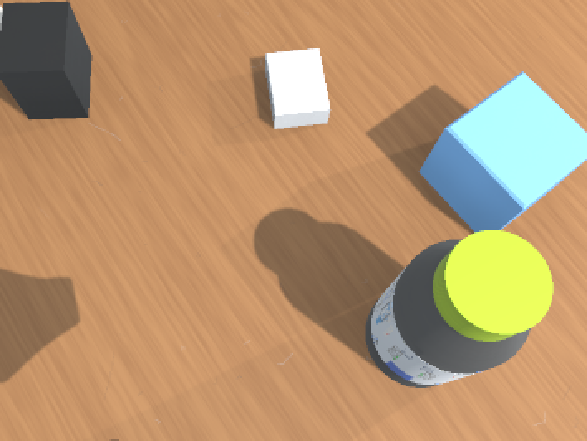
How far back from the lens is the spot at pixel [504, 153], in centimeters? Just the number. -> 24.1
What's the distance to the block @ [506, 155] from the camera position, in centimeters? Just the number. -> 24.1
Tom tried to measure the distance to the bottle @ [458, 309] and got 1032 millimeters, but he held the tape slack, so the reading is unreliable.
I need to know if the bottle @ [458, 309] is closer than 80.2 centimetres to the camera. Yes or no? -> yes
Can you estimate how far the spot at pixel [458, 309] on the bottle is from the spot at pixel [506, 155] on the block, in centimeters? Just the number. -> 9.7
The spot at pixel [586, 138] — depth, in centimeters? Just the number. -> 24.5
